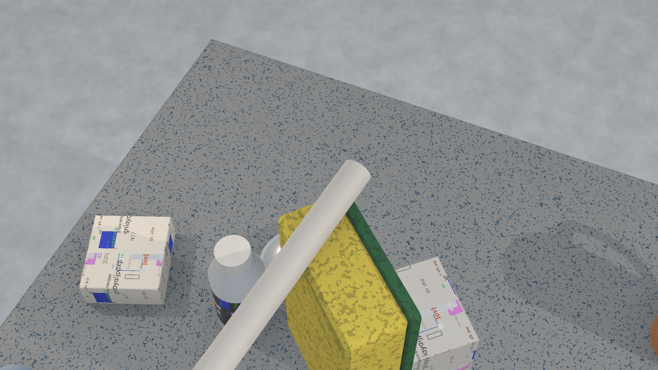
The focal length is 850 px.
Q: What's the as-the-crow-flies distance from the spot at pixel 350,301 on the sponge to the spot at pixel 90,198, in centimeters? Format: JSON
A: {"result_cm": 173.7}
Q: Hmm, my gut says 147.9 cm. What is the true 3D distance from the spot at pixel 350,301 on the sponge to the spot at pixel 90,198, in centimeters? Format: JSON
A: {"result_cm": 173.7}
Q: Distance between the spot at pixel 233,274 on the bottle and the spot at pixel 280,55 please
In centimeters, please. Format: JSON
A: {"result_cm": 162.5}
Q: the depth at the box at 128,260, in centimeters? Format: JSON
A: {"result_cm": 77.5}
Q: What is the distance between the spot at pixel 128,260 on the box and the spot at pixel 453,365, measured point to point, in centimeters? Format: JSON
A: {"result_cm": 34}
